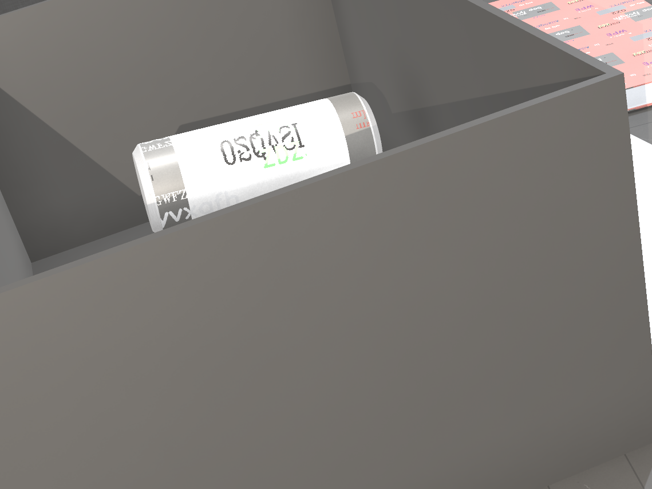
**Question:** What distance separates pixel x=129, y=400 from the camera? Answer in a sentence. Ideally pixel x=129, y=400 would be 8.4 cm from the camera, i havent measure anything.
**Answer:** Pixel x=129, y=400 has a depth from the camera of 37.8 cm.

